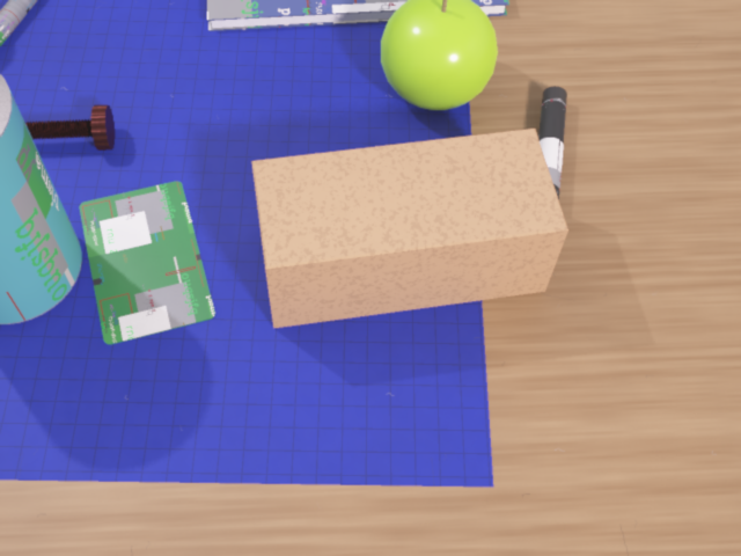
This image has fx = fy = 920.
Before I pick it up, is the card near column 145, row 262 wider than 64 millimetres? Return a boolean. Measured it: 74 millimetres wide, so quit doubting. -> True
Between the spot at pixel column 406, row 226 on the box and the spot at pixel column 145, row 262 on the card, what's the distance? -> ~195 millimetres.
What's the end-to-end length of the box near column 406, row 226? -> ~187 millimetres.
